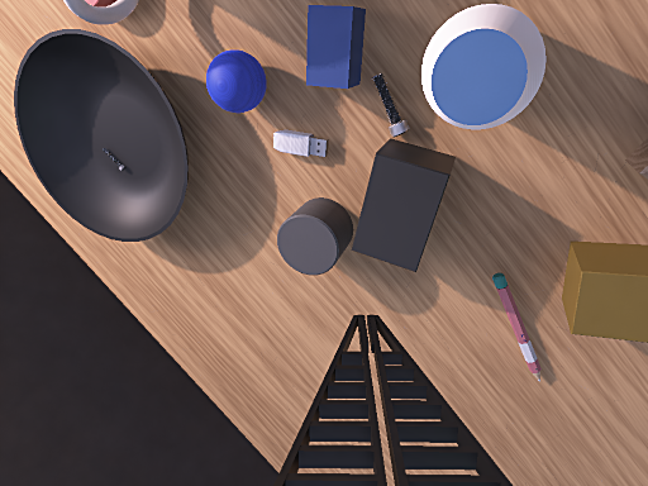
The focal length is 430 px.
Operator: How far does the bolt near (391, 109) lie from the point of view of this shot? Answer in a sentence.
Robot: The depth is 0.28 m.
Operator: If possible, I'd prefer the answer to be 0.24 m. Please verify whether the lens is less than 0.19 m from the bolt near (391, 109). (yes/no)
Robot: no
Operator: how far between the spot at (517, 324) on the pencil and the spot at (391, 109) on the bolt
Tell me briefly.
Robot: ~0.17 m
